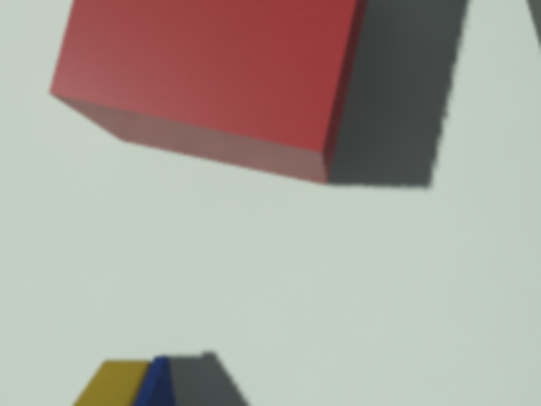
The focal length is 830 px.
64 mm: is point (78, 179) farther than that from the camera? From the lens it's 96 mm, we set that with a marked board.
yes
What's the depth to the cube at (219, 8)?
72 mm
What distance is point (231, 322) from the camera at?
93 mm
